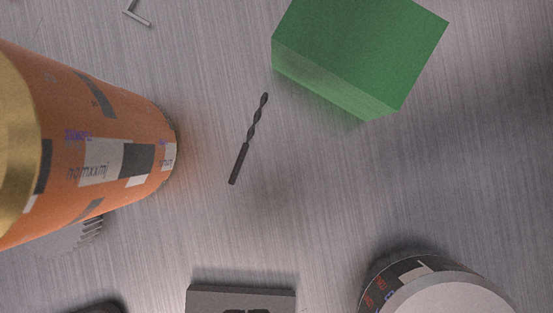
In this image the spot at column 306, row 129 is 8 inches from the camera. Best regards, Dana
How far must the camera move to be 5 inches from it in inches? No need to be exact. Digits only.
3
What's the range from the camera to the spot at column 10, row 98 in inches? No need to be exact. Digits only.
3
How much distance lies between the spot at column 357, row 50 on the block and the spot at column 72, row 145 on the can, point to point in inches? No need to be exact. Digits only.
5
